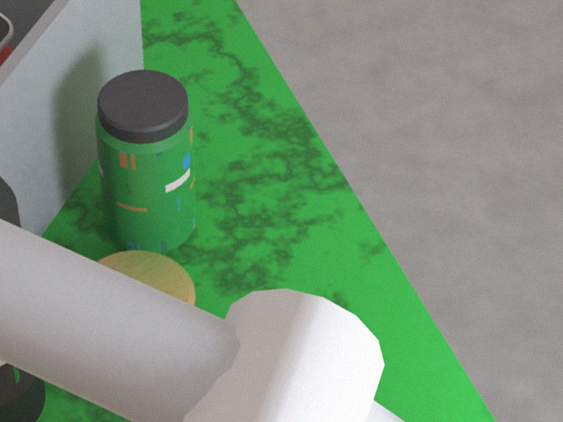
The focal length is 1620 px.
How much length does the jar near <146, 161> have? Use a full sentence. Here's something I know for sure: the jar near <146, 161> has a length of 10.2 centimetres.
The overall length of the jar near <146, 161> works out to 10.2 centimetres.
